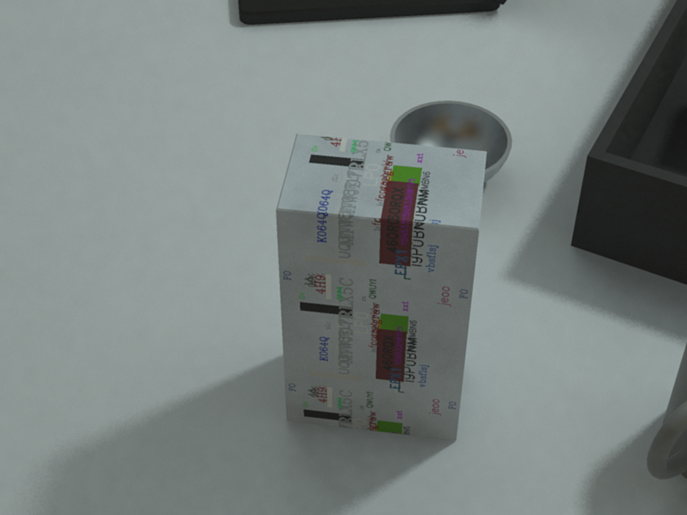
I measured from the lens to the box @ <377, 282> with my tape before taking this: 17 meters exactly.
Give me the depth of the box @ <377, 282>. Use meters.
17 meters can't be right. It looks like about 0.6 meters.

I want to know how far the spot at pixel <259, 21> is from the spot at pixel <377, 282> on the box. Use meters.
0.417 meters

